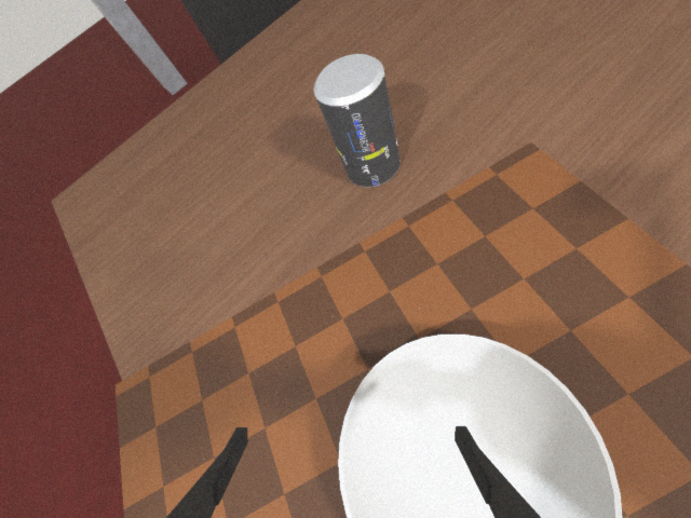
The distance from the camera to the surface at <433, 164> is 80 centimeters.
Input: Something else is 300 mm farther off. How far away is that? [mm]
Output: 1100
